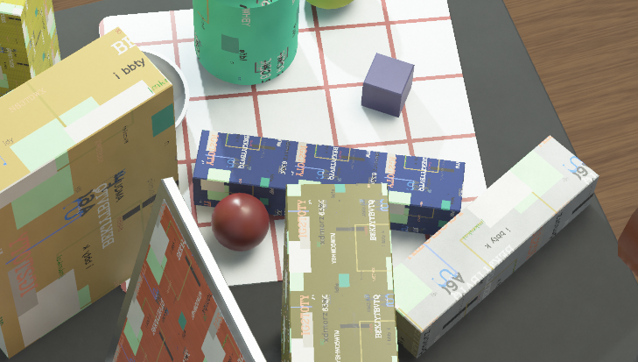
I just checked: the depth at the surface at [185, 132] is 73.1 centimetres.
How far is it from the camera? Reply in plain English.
The depth is 73.1 centimetres.
